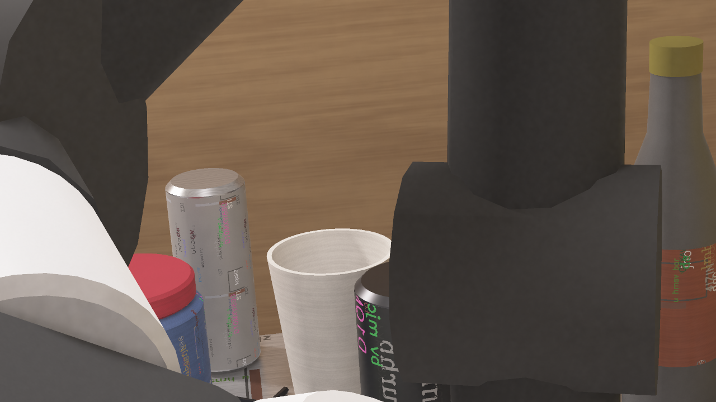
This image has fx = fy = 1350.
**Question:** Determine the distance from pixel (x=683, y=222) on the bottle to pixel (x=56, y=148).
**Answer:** About 52.4 cm

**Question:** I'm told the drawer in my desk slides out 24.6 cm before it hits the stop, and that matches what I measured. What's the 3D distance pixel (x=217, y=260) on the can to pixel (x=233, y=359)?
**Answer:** About 7.3 cm

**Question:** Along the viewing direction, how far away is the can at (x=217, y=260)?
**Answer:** About 89.4 cm

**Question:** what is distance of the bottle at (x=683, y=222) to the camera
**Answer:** About 77.6 cm

